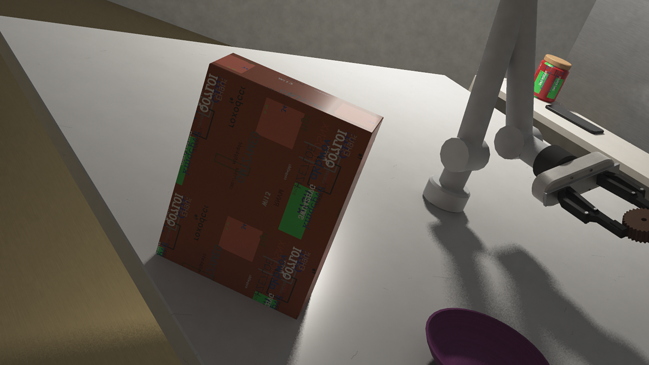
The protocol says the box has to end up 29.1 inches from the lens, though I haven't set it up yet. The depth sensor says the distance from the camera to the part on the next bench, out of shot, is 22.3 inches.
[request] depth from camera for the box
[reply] 27.4 inches
